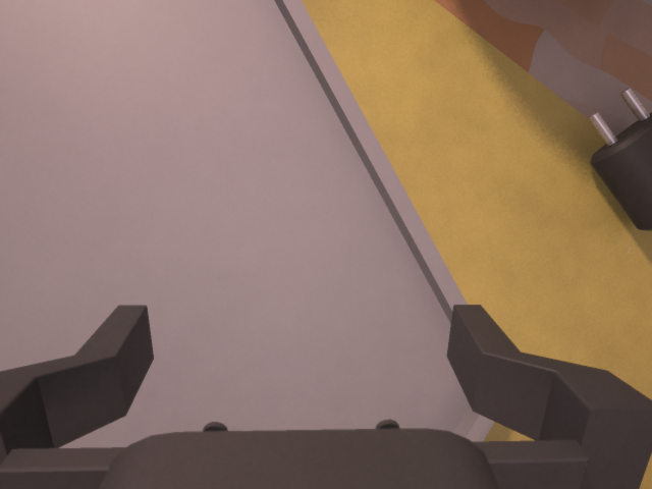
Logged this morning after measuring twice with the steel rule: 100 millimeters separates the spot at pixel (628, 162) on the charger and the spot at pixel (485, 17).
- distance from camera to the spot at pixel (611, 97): 252 millimeters.
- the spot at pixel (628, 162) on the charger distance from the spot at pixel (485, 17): 100 millimeters.
